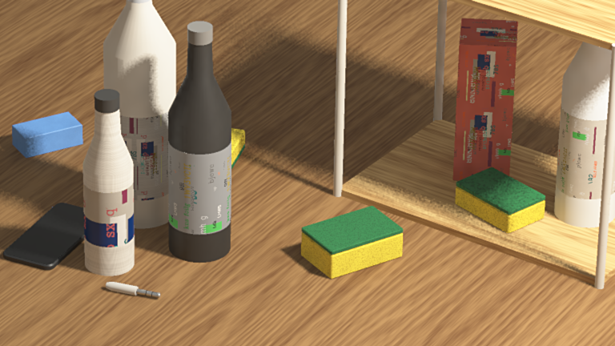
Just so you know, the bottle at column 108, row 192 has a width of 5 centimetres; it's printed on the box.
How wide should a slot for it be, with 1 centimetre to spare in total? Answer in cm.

That comes to 6 centimetres.

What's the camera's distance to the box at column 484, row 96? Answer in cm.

Seen from the camera, the box at column 484, row 96 lies at a depth of 341 centimetres.

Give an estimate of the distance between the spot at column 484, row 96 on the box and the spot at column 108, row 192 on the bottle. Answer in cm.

Taking depth into account, the spot at column 484, row 96 on the box and the spot at column 108, row 192 on the bottle are 43 centimetres apart.

